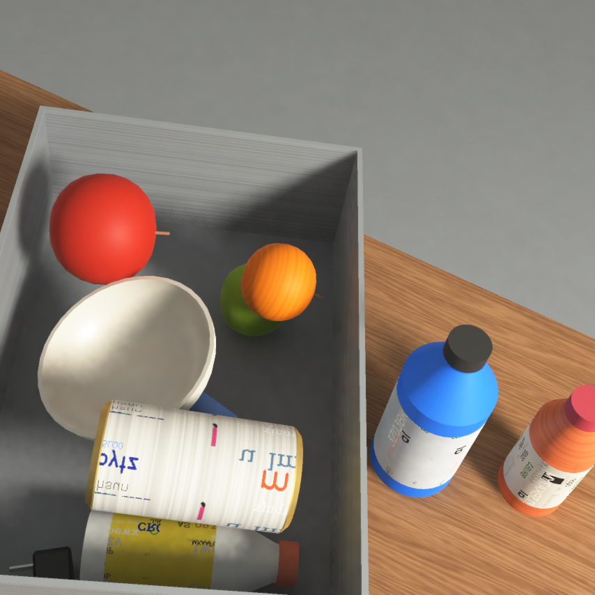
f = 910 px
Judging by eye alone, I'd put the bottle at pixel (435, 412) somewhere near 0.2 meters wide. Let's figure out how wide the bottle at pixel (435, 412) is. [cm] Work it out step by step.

Distance from the camera ≈ 62.8 cm
Endpoints: (393, 390), (481, 429)
Size in pixels = √((481 - 393)² + (429 - 390)²) = 96 px
True size = distance from the camera · size in pixels / focal length = 62.8 · 96 / 910 = 6.6 cm
